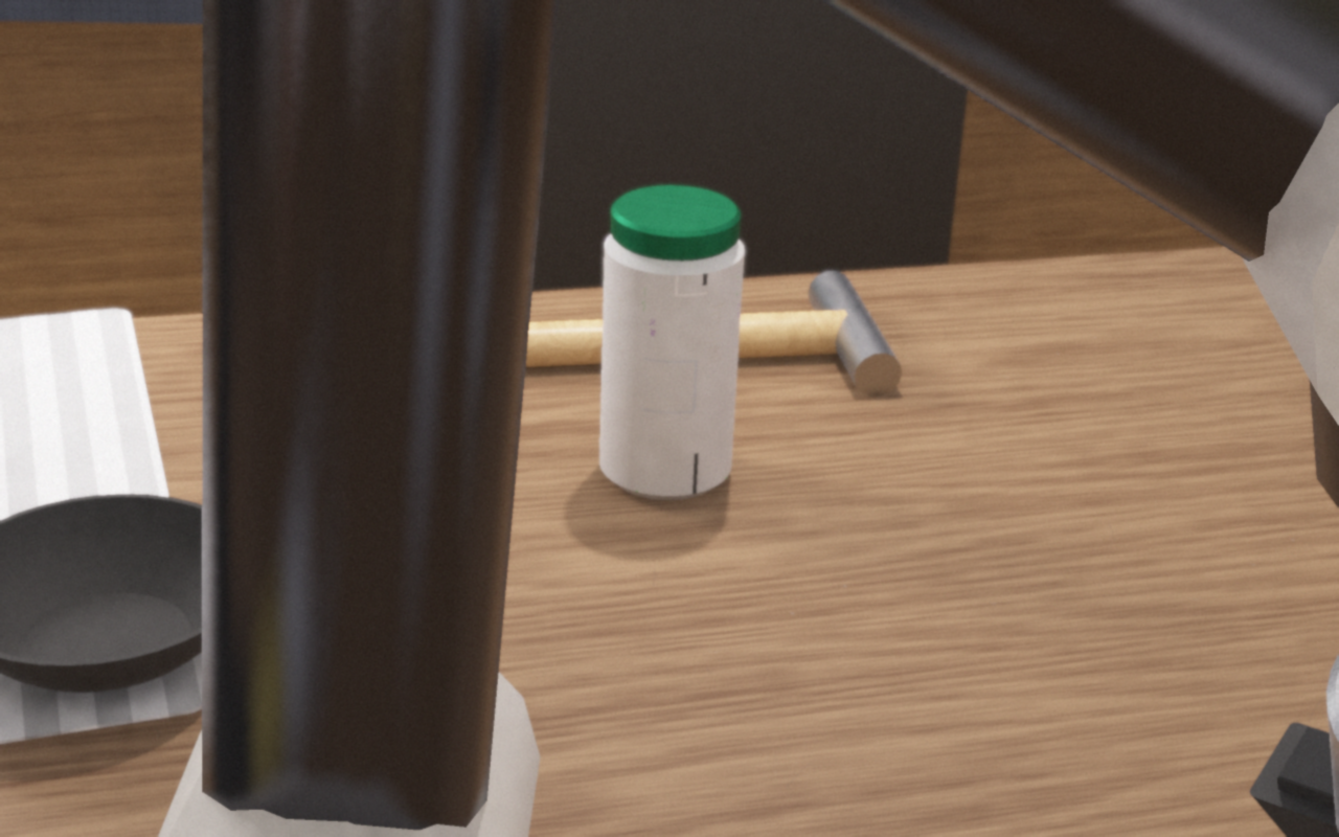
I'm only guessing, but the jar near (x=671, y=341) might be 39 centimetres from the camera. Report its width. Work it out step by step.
Depth ≈ 93.5 cm
Edges: (603, 340), (738, 345)
Apparent span = sqrt((738 - 603)^2 + (345 - 340)^2) = 135 px
Focal length ≈ 1960 px
Real span = depth * apparent span / focal length = 93.5 * 135 / 1960 = 6.4 cm
